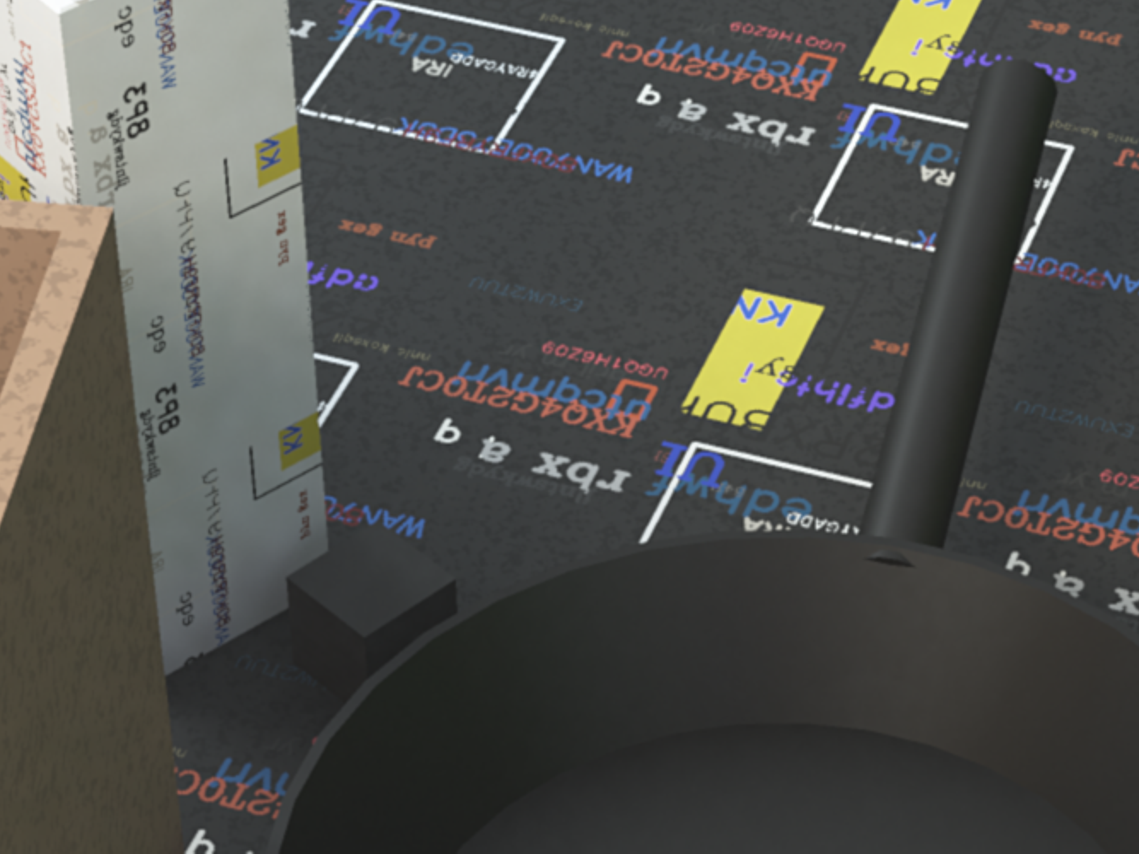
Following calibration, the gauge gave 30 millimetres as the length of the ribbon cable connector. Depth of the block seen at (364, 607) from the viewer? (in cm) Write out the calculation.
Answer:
Physical size ≈ 4.3 cm
Endpoints: (294, 657), (422, 553)
Size in pixels = √((422 − 294)² + (657 − 553)²) = 165 px
Focal length ≈ 4250 px
Distance from the camera = focal length × physical size / size in pixels = 4250 × 4.3 / 165 = 110.8 cm
